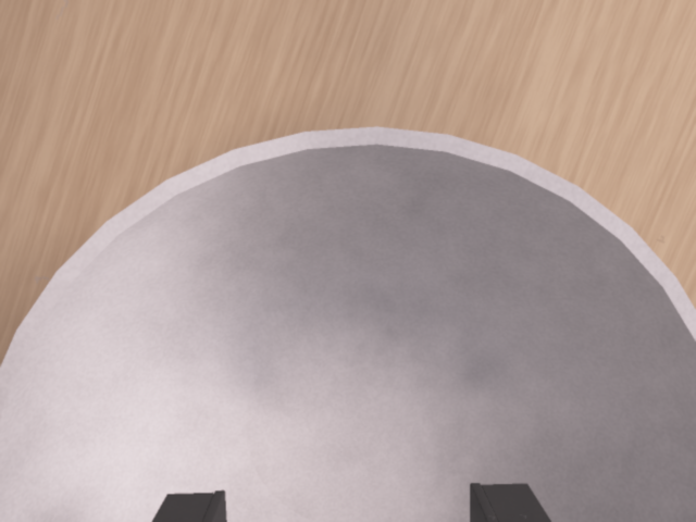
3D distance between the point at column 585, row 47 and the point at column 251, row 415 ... 0.13 metres
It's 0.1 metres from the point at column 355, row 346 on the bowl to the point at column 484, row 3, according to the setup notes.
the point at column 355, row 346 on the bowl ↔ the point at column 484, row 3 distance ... 0.1 metres
